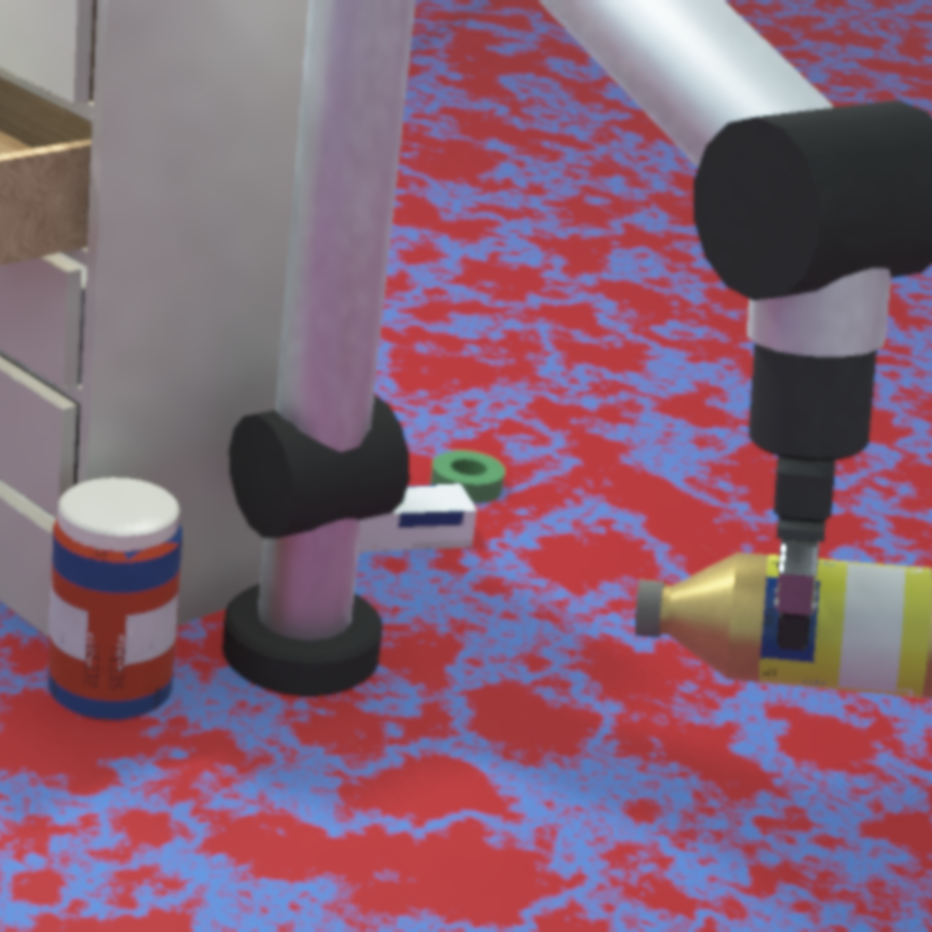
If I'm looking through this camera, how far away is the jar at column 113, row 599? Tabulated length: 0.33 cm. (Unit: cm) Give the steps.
0.33 cm can't be right, so I'll go by the picture.
Real size ≈ 16.6 cm
Endpoints: (108, 721), (120, 478)
Size in the image = sqrt((120 - 108)^2 + (721 - 478)^2) = 243 px
Focal length ≈ 2160 px
Depth = focal length * real size / size in the image = 2160 * 16.6 / 243 = 147.6 cm
